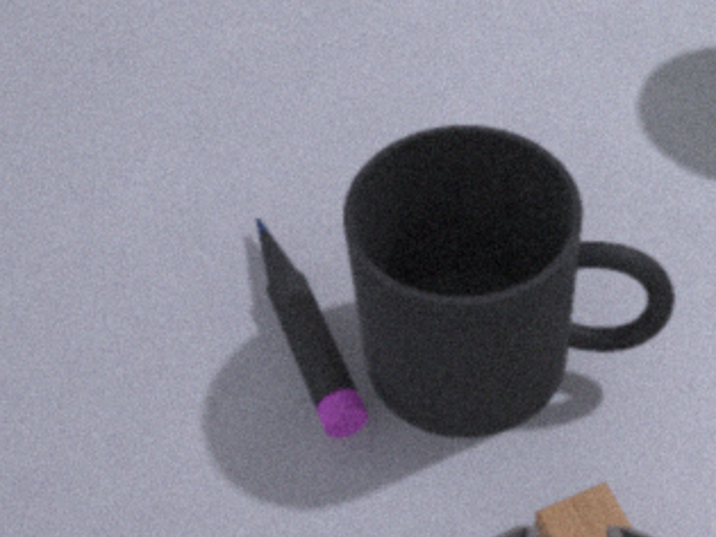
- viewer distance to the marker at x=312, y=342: 17 inches.
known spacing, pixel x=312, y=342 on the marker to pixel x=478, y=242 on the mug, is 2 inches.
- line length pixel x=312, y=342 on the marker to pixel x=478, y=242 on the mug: 2 inches.
